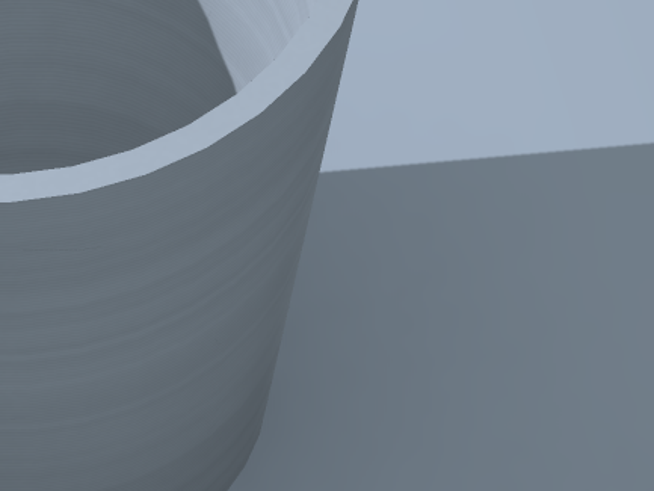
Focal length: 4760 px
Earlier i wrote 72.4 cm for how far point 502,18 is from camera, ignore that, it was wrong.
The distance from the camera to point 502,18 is 52.1 cm.
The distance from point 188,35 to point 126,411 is 4.6 cm.
